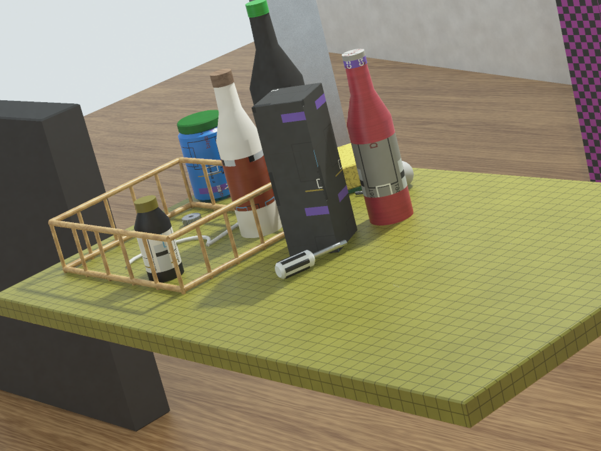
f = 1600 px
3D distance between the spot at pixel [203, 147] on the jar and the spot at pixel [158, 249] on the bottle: 0.3 m
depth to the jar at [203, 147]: 2.4 m
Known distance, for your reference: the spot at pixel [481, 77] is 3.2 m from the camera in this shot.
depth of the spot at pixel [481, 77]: 3.2 m
